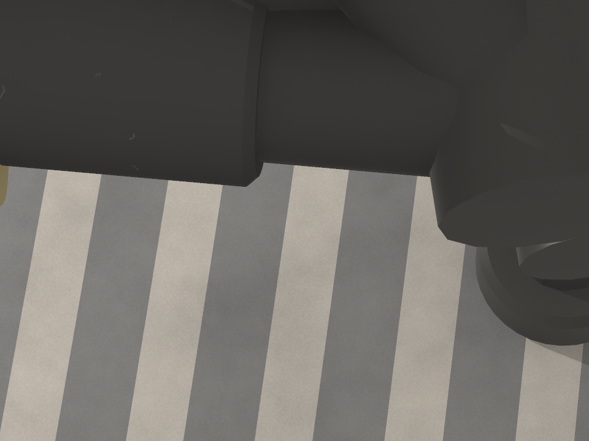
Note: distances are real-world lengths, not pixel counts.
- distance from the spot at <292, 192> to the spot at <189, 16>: 397 millimeters
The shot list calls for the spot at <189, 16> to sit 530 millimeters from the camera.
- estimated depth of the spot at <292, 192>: 926 millimeters
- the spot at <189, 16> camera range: 531 millimeters
